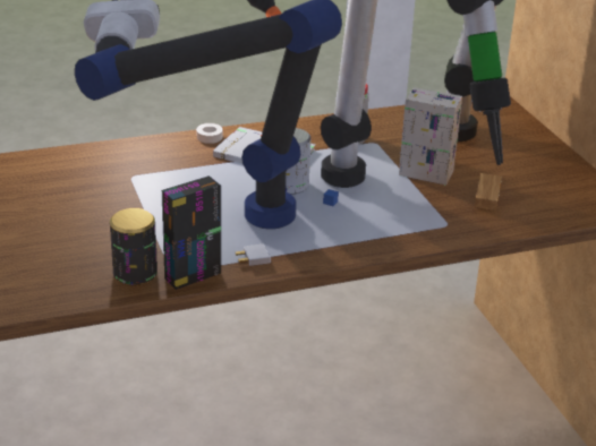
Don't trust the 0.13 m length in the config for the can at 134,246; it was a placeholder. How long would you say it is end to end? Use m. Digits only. 0.12
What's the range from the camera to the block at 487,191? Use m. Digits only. 1.99
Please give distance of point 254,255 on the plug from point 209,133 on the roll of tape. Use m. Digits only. 0.46
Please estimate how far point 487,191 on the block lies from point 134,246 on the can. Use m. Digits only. 0.7
